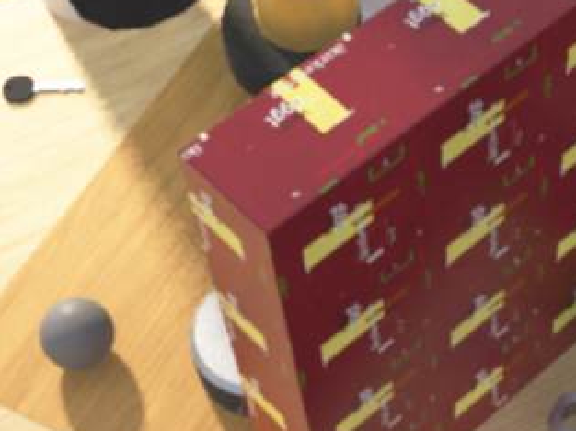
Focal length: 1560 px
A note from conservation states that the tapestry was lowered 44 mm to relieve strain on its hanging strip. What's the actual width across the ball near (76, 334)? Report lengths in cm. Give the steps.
Distance ≈ 88.6 cm
Edge pixels: (50, 360), (102, 307)
Size in the image = √((102 − 50)² + (360 − 307)²) = 74 px
True size = distance × size in the image / focal length = 88.6 × 74 / 1560 = 4.2 cm
